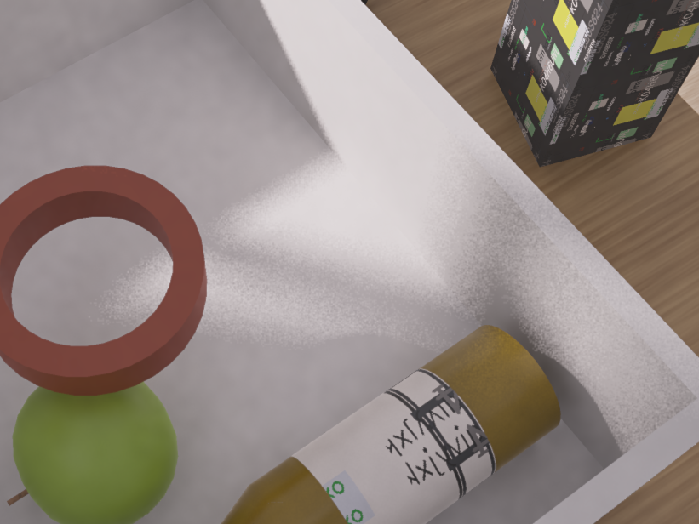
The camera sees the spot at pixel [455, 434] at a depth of 0.458 m.
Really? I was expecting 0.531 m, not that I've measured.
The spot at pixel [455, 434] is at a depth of 0.458 m.
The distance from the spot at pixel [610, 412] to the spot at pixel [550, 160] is 0.173 m.
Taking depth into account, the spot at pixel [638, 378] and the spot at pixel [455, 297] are 0.134 m apart.
